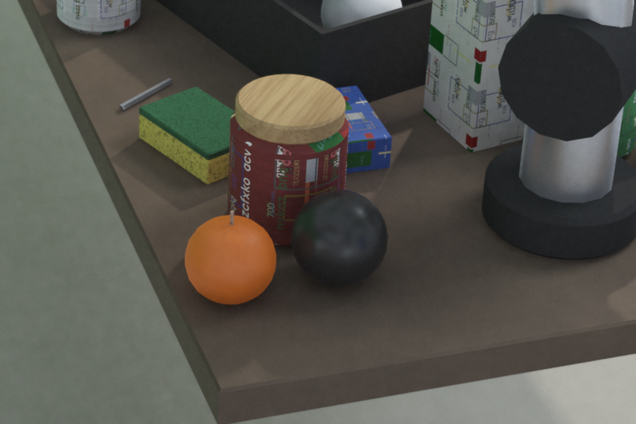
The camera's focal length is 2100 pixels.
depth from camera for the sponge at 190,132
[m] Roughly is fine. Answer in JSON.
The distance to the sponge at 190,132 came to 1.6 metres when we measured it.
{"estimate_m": 1.6}

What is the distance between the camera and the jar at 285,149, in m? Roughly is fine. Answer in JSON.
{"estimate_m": 1.5}

